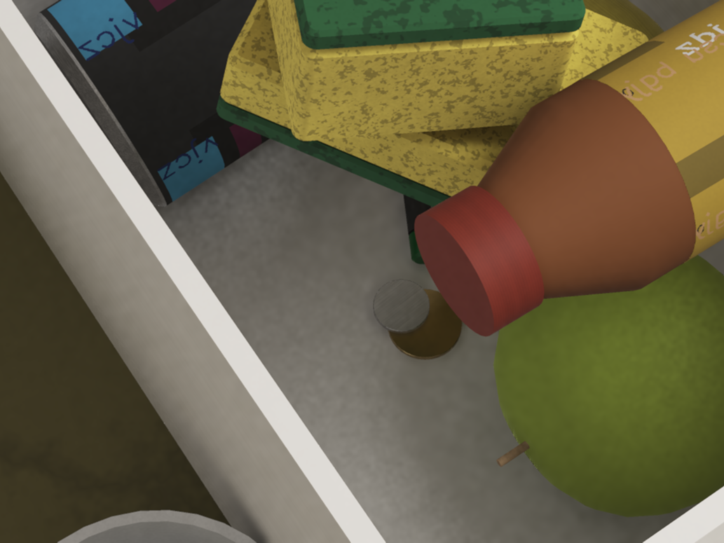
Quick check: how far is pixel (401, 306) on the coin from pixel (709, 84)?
approx. 20.5 cm
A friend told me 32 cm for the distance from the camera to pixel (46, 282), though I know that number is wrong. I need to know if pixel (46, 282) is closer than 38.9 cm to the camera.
no
